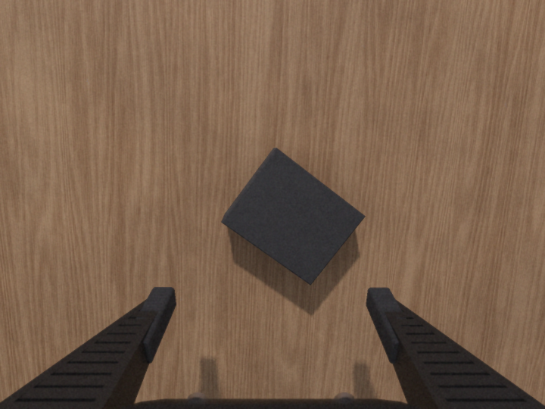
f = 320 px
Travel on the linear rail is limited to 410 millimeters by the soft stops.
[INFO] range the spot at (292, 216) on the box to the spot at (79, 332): 151 millimeters
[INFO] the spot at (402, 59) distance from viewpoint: 183 millimeters
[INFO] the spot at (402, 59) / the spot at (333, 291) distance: 144 millimeters
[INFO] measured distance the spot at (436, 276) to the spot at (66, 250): 227 millimeters
